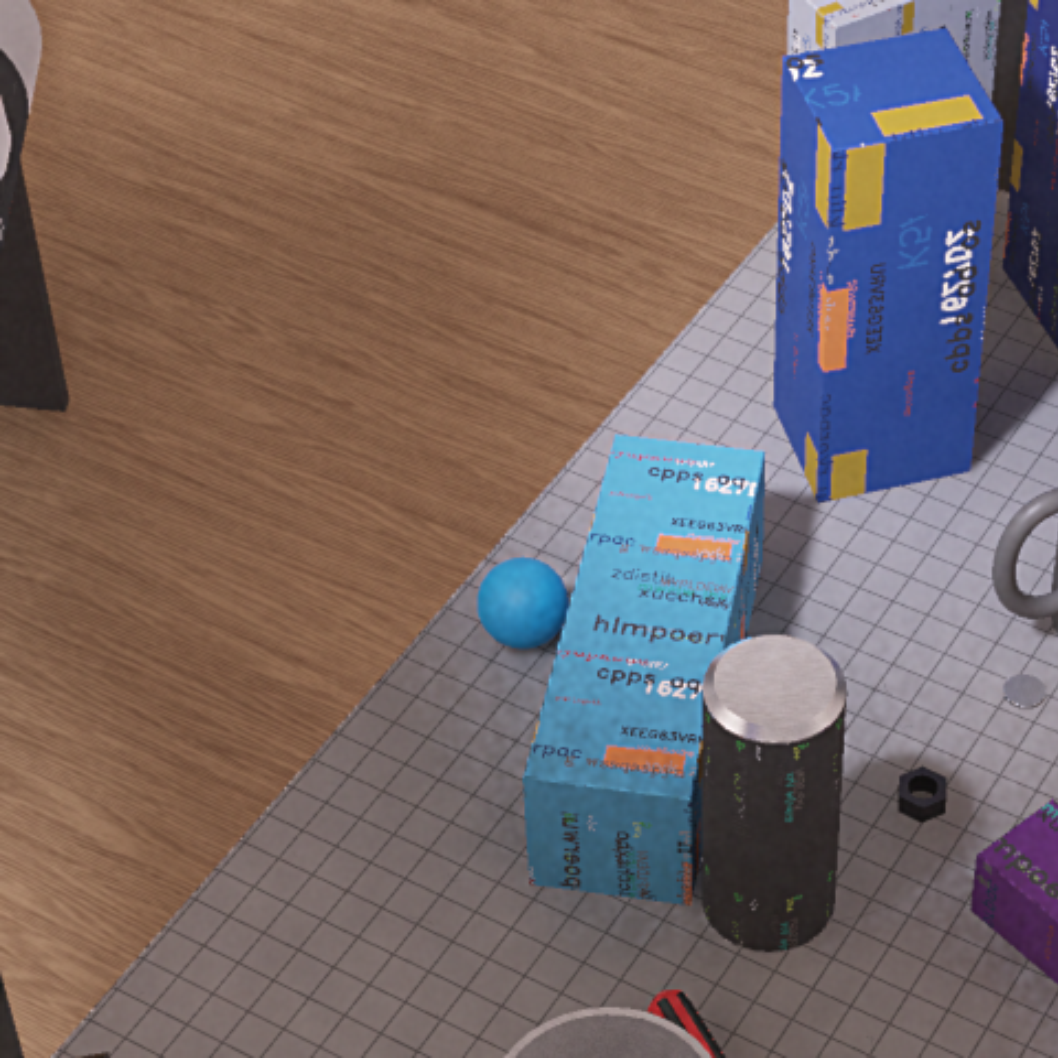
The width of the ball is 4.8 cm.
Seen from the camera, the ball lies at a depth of 153.6 cm.
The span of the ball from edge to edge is 4.8 cm.
